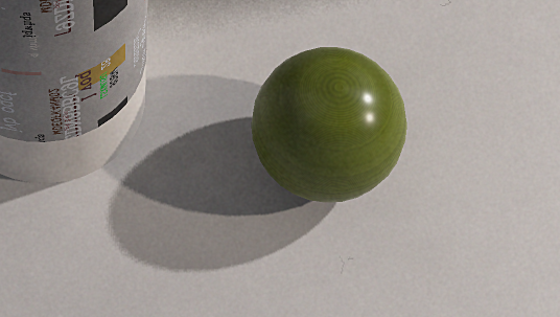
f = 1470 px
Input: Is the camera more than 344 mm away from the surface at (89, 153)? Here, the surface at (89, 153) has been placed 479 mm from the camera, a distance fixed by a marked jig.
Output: yep
